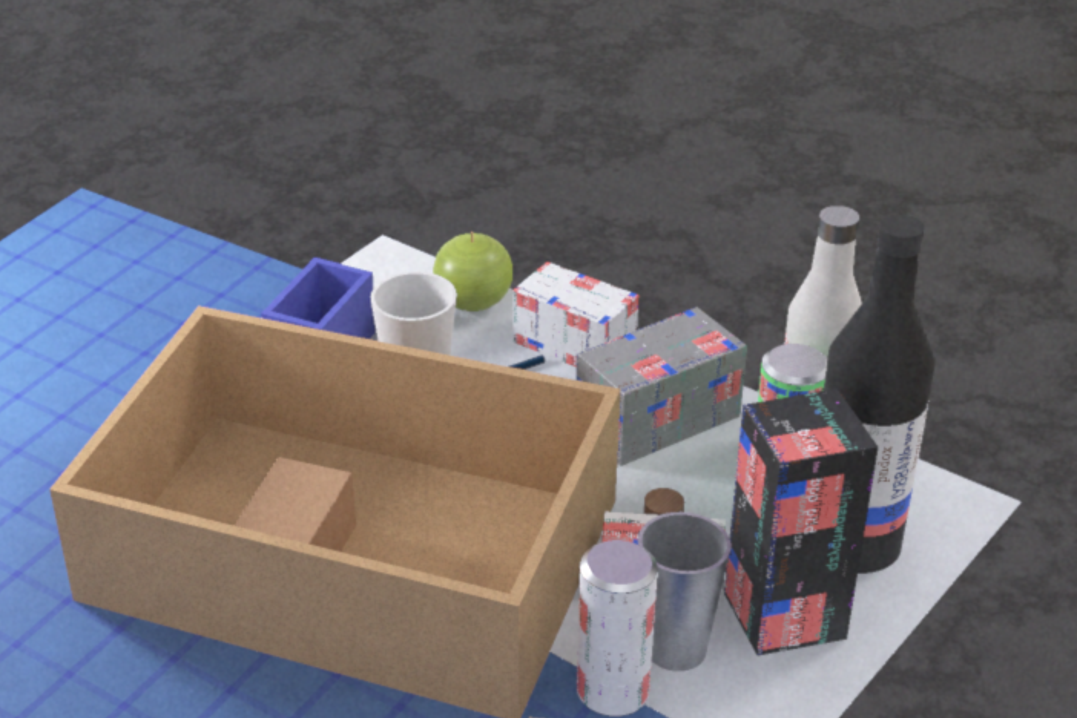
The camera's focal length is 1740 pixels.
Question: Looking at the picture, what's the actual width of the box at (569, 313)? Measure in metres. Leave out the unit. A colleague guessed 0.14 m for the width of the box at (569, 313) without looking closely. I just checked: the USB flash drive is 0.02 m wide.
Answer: 0.11

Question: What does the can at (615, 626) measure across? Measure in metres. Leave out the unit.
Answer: 0.05

